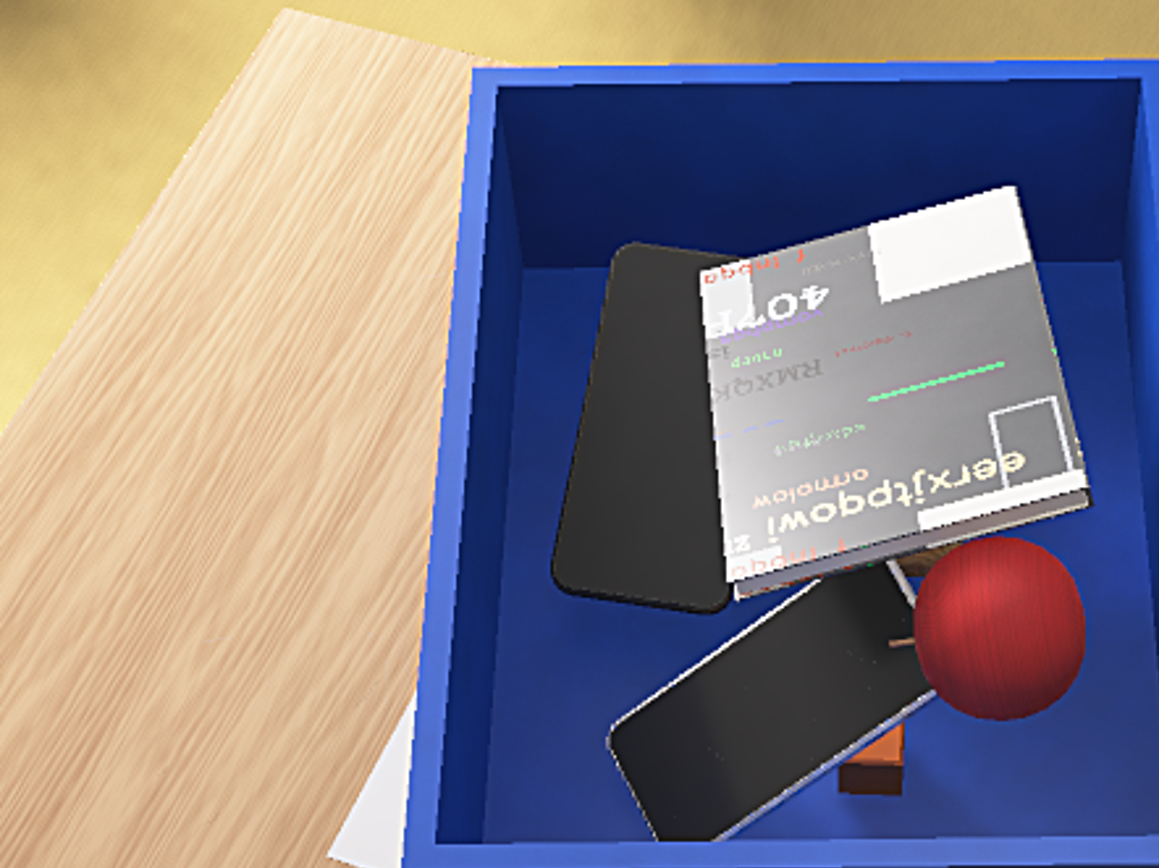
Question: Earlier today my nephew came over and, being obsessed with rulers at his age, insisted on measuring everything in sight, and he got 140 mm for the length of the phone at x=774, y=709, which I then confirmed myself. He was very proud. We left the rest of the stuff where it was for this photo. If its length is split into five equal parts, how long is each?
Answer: 28 mm

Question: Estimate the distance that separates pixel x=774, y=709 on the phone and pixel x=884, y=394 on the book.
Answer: Roughly 135 mm

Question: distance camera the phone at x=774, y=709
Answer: Roughly 1152 mm

